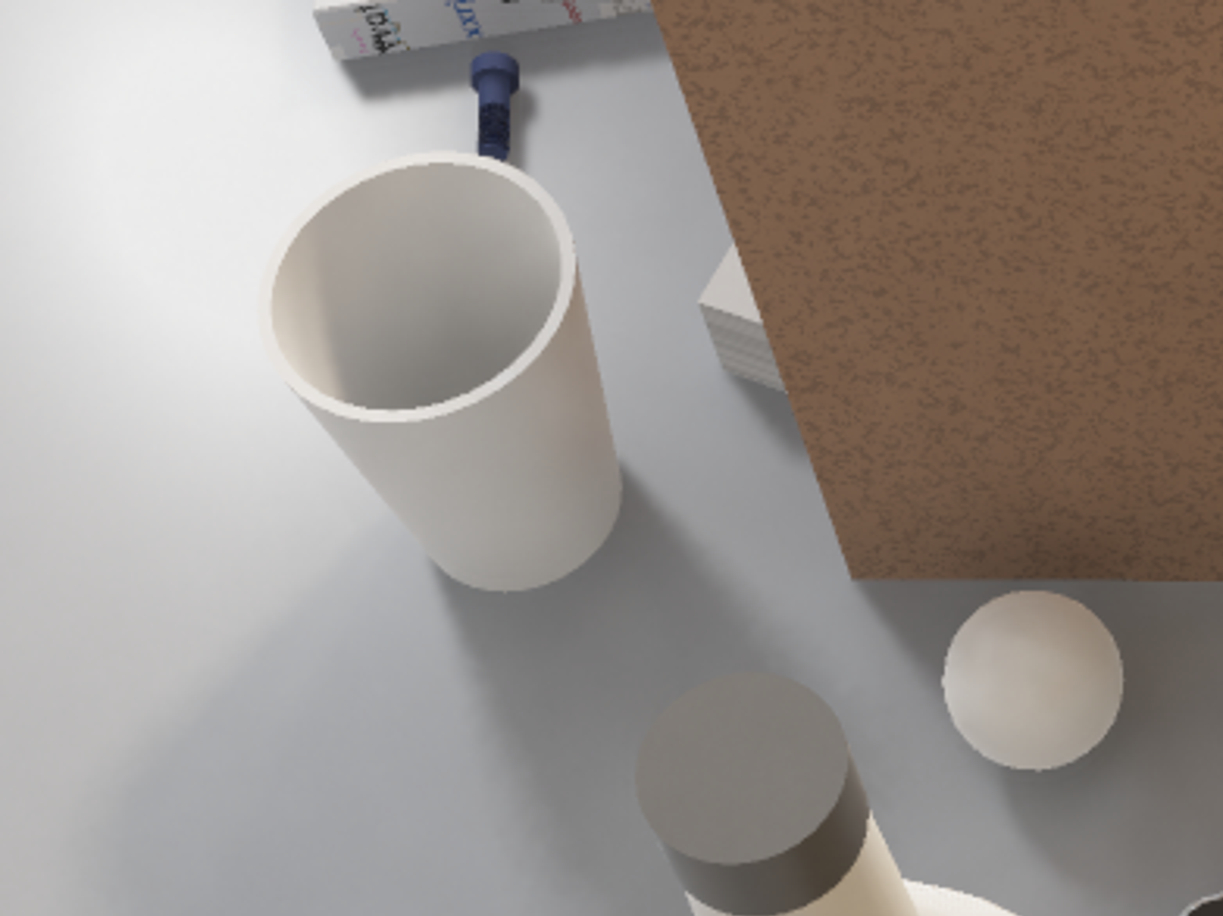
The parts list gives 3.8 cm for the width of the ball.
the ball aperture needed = 3.8 cm
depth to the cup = 90.2 cm
